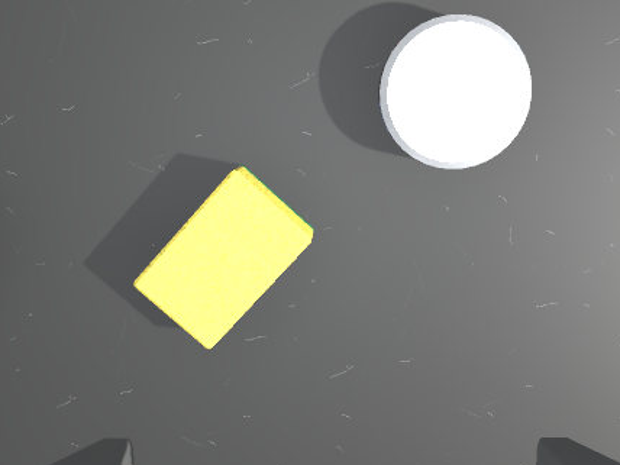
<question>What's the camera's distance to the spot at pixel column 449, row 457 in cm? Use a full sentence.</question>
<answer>The scene depth at the spot at pixel column 449, row 457 is 47.3 cm.</answer>
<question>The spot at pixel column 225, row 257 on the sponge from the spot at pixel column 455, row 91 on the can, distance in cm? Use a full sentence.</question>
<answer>A string stretched from the spot at pixel column 225, row 257 on the sponge to the spot at pixel column 455, row 91 on the can would measure 16.3 cm.</answer>
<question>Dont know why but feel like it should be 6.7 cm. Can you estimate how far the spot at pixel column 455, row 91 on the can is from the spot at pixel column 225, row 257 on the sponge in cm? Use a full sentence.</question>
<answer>The direct distance between the spot at pixel column 225, row 257 on the sponge and the spot at pixel column 455, row 91 on the can works out to 16.3 cm.</answer>
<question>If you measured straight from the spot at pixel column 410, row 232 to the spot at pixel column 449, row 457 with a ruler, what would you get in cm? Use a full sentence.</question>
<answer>The distance from the spot at pixel column 410, row 232 to the spot at pixel column 449, row 457 is 15.9 cm.</answer>
